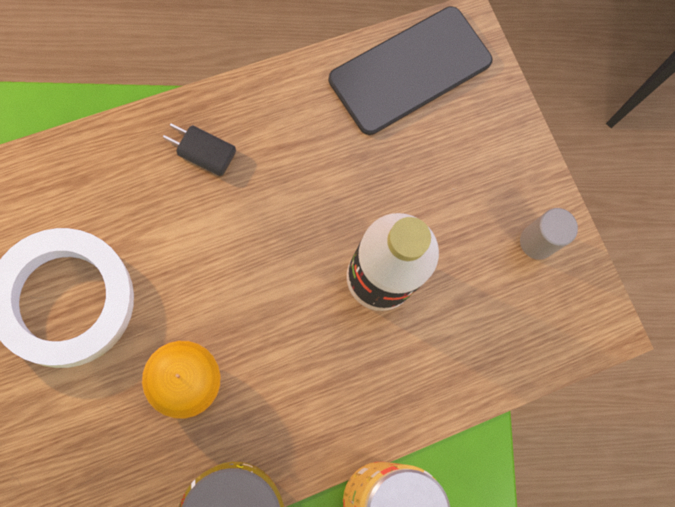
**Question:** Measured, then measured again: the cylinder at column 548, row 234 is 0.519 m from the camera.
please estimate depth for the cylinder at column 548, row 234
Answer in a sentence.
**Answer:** The z-distance from the camera to the cylinder at column 548, row 234 is 0.519 m.

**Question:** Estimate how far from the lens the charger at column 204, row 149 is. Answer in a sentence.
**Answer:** The scene depth at the charger at column 204, row 149 is 0.54 m.

